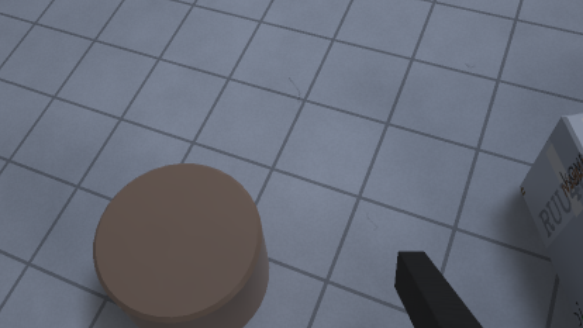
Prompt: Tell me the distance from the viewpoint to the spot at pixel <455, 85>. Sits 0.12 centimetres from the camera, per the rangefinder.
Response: About 21.8 centimetres, going by the photo. Is 0.12 centimetres a typo?

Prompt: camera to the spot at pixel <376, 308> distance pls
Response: 17.8 centimetres.

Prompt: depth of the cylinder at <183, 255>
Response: 15.7 centimetres.

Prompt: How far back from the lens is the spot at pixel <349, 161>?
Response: 20.4 centimetres.

